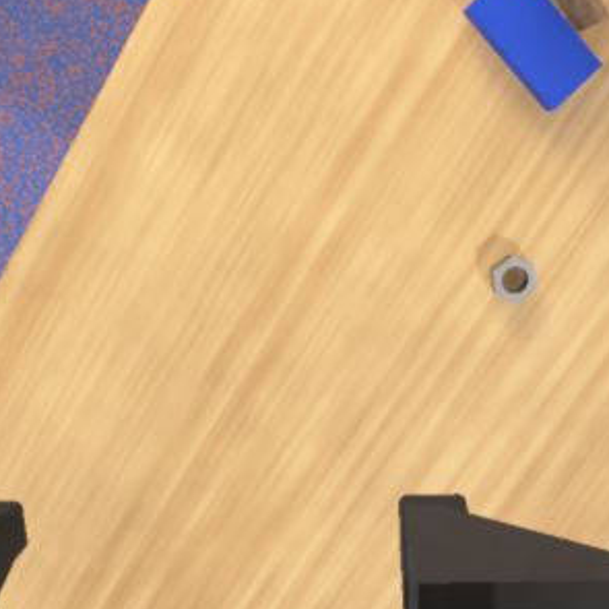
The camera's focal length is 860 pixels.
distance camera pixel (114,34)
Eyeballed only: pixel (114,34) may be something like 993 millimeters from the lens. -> Around 1213 millimeters
